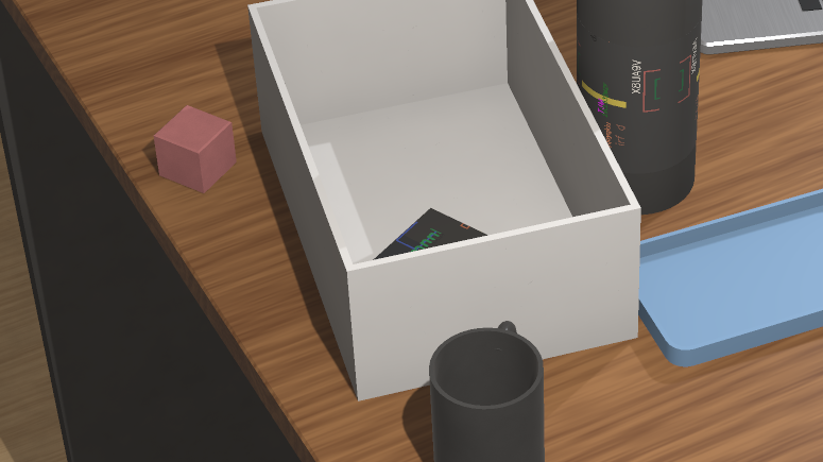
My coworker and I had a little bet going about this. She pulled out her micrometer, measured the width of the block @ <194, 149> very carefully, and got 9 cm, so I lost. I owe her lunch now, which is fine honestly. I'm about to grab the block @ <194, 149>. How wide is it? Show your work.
Physical size: about 9.0 cm (your figure)
There's nothing to calculate: the width is 9.0 cm.
